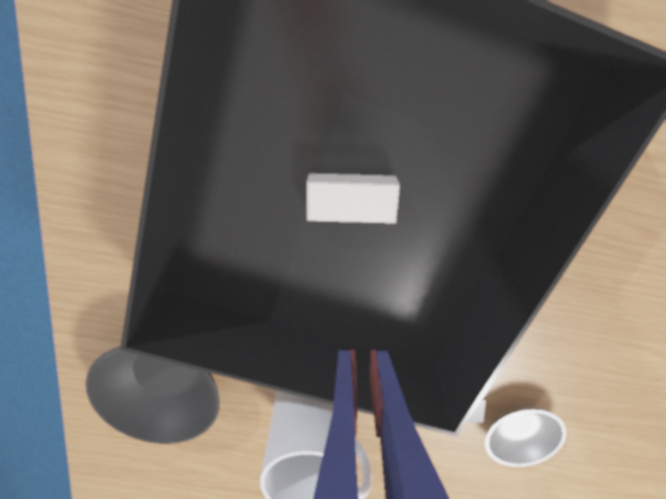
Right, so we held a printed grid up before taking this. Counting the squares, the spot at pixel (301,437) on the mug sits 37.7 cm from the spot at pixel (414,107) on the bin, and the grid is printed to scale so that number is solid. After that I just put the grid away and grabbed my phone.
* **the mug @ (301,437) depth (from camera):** 45.8 cm.
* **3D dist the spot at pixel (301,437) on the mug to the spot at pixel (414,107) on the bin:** 37.7 cm.
